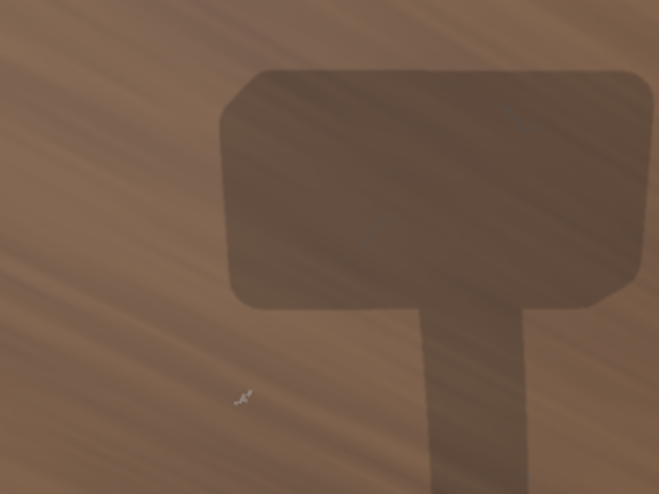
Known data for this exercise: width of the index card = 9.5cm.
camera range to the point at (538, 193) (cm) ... 13.4
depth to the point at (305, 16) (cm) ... 12.5
